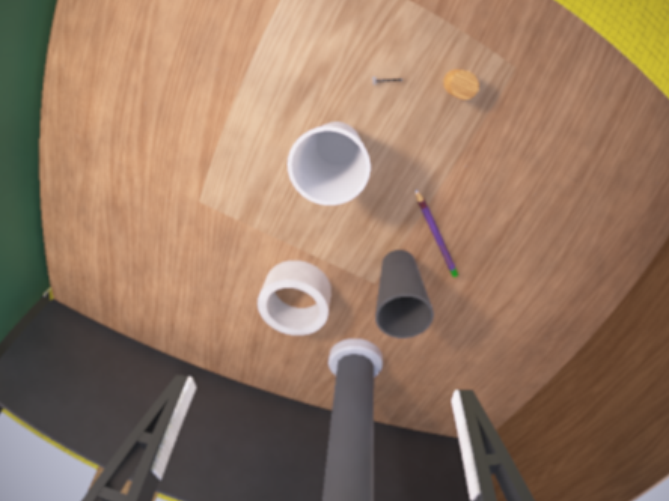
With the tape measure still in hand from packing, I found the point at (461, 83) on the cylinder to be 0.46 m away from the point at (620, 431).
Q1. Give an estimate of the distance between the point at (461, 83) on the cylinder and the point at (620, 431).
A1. 0.46 m

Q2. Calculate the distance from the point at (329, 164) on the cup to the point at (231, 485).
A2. 0.429 m

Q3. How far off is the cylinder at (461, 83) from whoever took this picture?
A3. 0.276 m

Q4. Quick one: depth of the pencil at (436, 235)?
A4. 0.378 m

